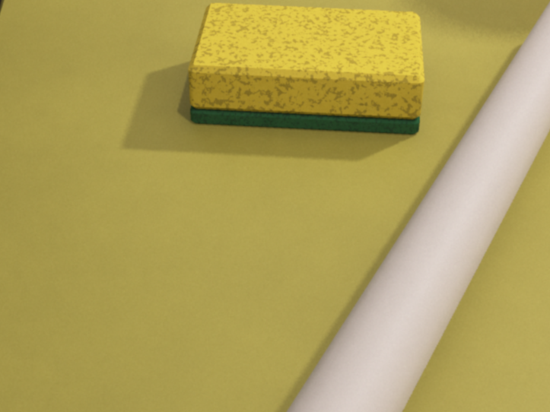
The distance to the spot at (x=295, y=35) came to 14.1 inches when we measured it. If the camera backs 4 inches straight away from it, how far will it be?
It works out to 18.1 inches.

